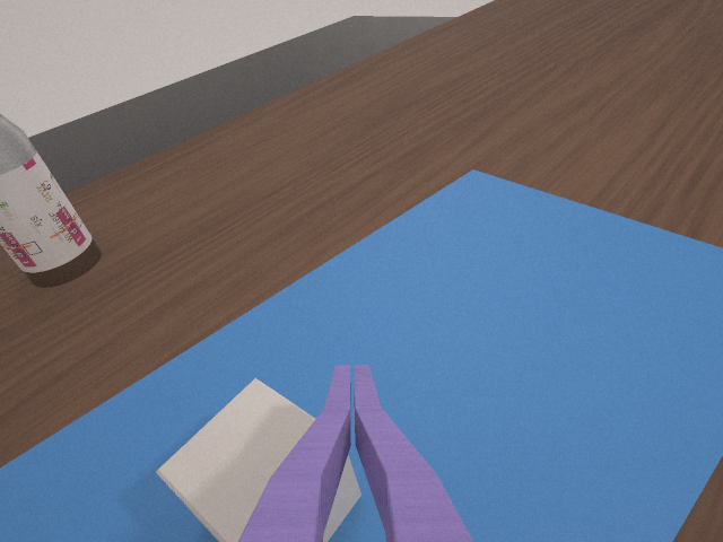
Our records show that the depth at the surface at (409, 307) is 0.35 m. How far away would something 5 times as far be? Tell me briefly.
That would be 1.75 m.
